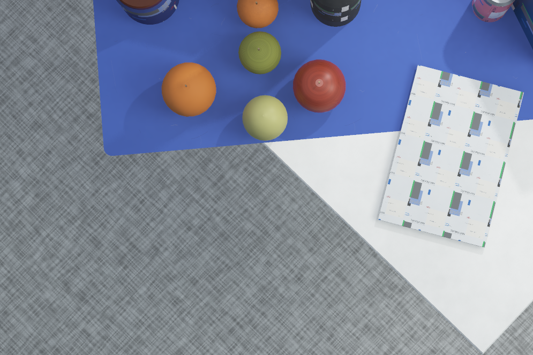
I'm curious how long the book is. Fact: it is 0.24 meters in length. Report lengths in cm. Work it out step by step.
Physical size = 24.0 cm (from the question)
No estimate is needed, so the answer is 24.0 cm.
